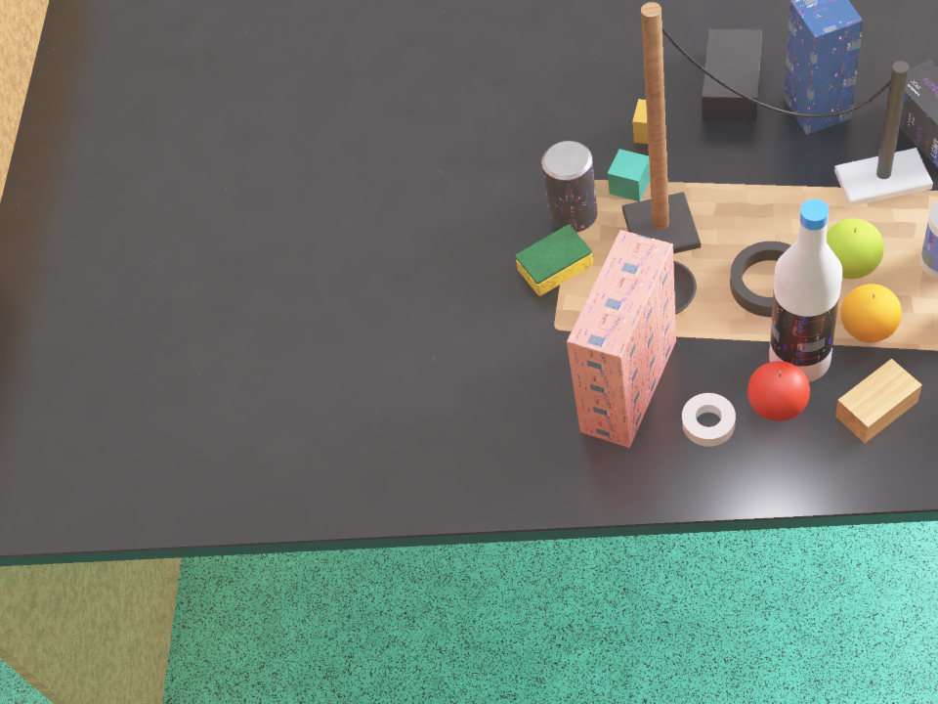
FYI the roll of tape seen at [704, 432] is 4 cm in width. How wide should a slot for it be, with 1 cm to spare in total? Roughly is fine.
5 cm
